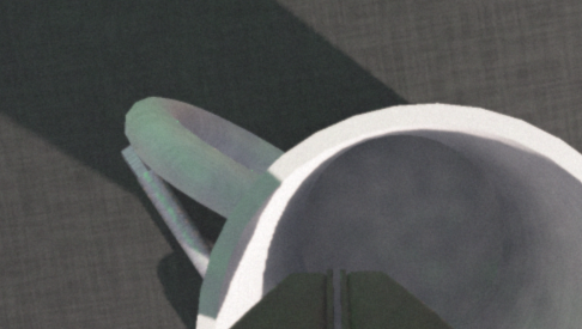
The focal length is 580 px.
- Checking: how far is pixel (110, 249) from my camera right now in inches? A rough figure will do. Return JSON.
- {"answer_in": 8}
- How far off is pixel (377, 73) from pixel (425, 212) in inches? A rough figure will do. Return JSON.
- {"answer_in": 2}
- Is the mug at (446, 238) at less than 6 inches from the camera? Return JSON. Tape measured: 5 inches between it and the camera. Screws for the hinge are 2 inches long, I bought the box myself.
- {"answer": true}
